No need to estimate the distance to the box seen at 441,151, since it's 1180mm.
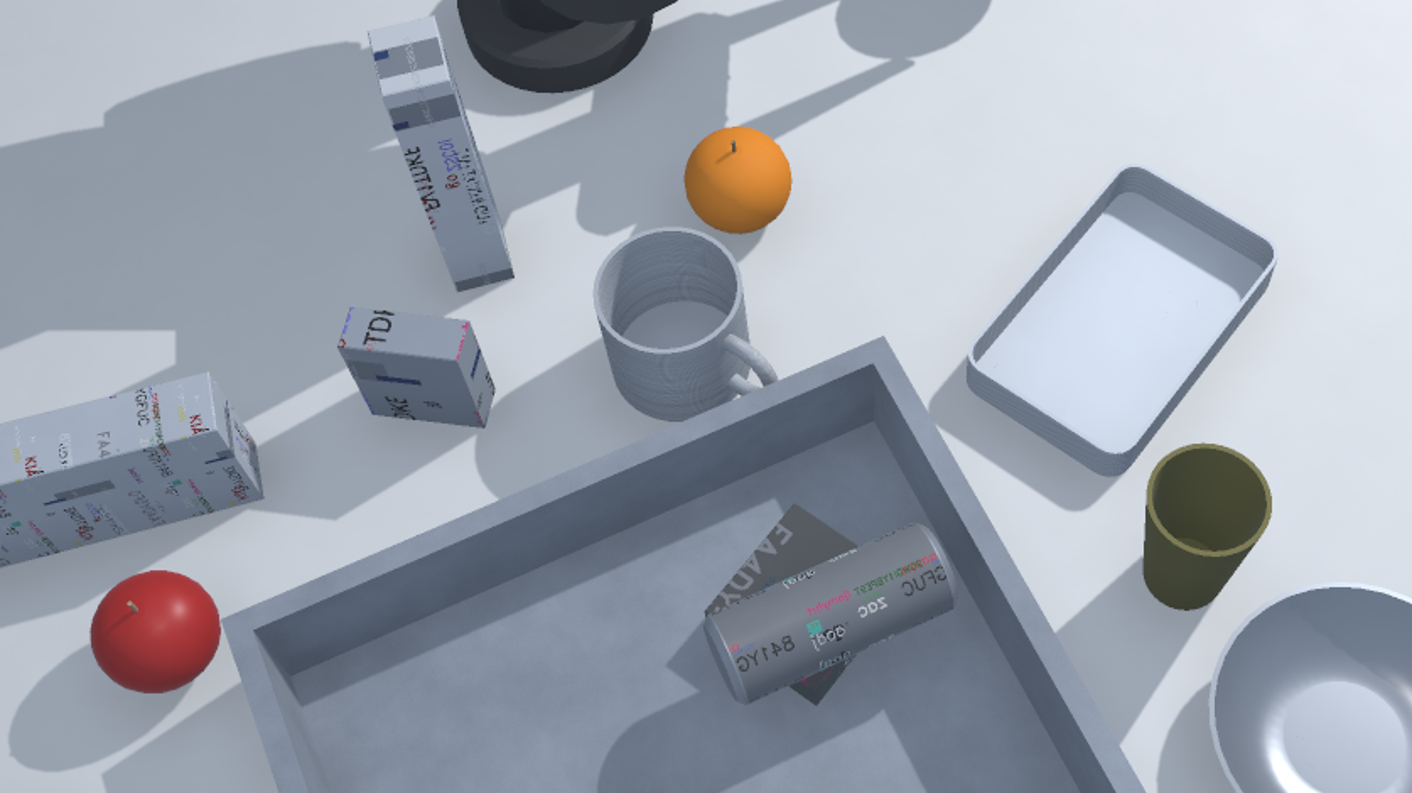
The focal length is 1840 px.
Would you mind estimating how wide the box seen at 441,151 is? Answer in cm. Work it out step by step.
Distance from the camera = 118.0 cm (as stated)
Endpoints: (409, 164), (474, 143)
Span in pixels = √((474 - 409)² + (164 - 143)²) = 68 px
Physical span = distance from the camera × span in pixels / focal length = 118.0 × 68 / 1840 = 4.4 cm
